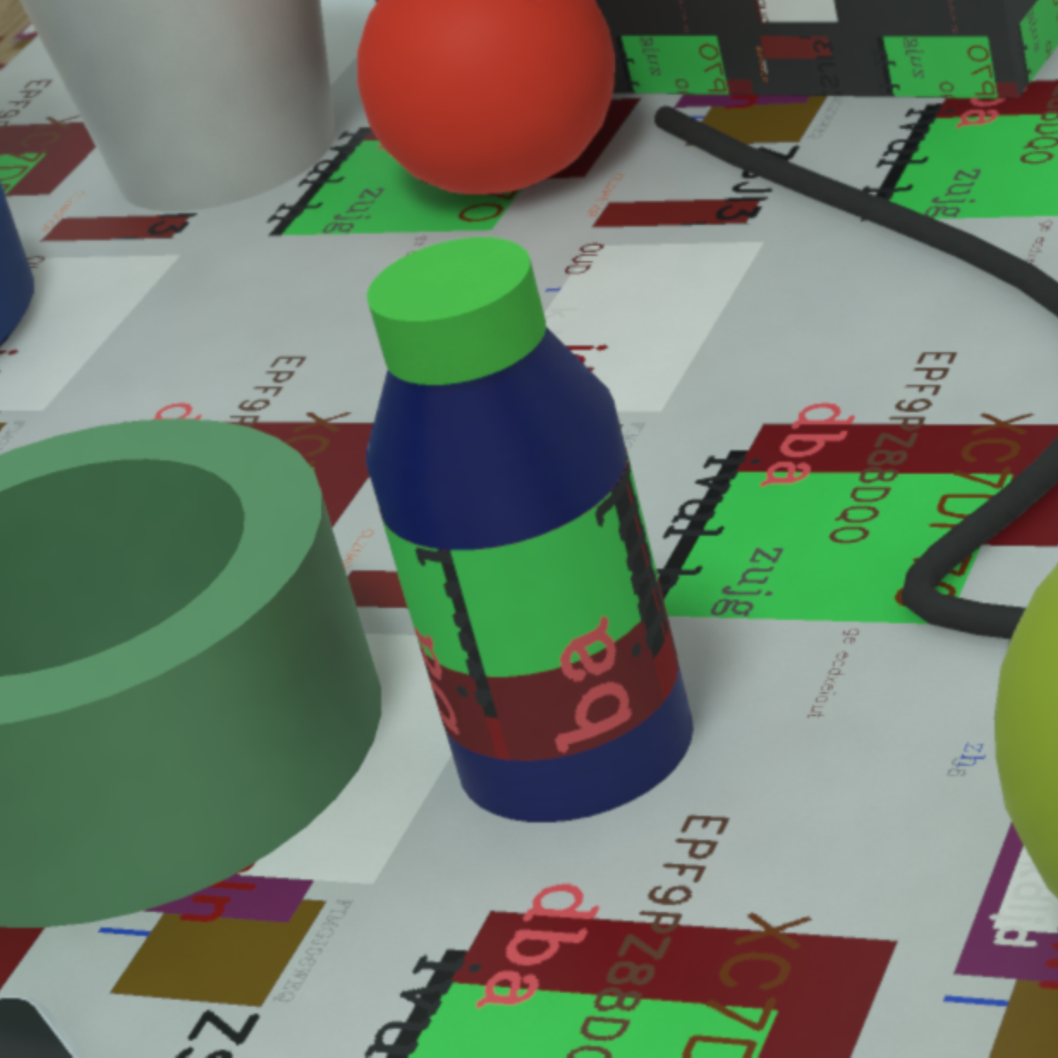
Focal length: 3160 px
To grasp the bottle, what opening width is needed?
46 millimeters
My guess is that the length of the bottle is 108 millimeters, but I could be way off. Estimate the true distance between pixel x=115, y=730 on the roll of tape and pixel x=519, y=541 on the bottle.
84 millimeters
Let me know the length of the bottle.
112 millimeters
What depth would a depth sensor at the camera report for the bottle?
563 millimeters
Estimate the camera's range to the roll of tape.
582 millimeters
